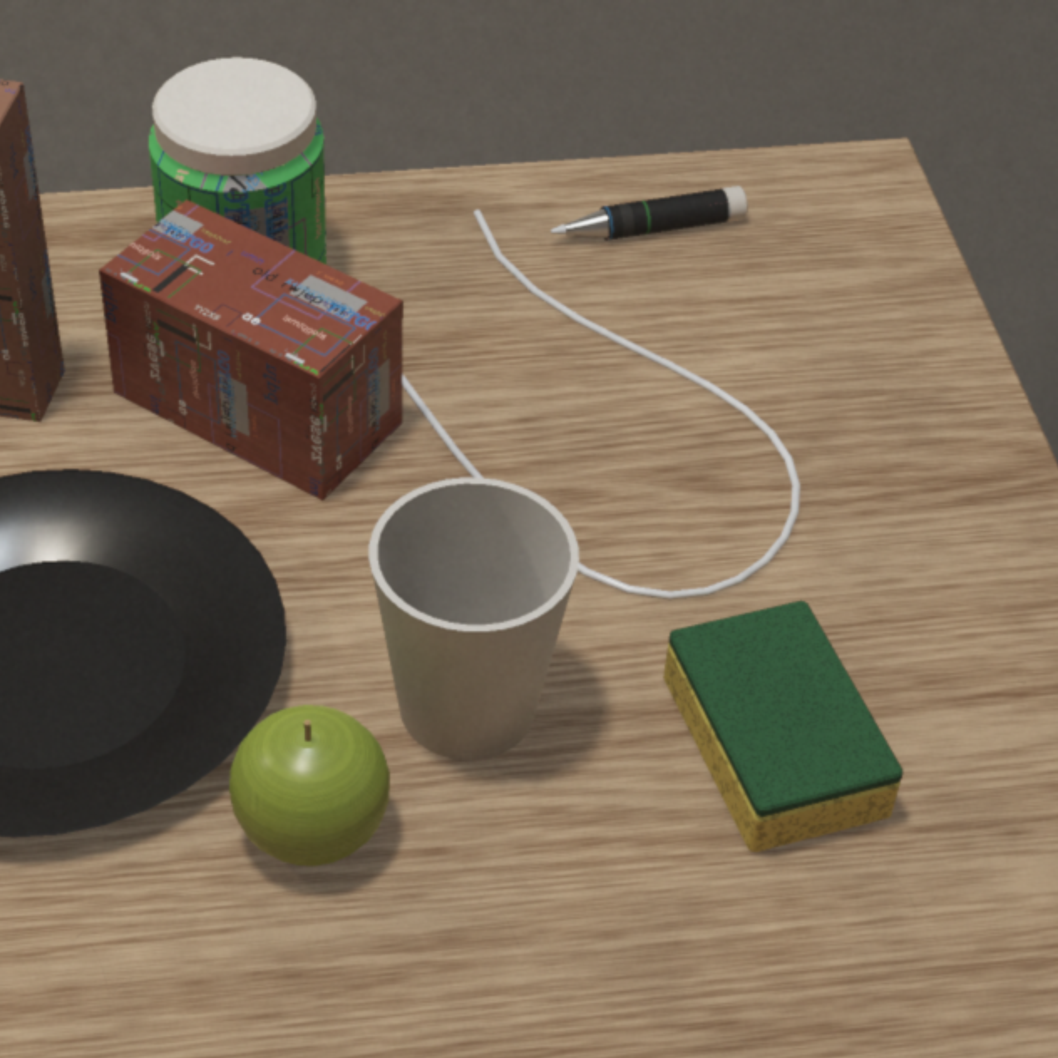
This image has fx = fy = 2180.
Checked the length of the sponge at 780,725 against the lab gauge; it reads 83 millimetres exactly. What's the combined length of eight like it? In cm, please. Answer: 66.4cm.
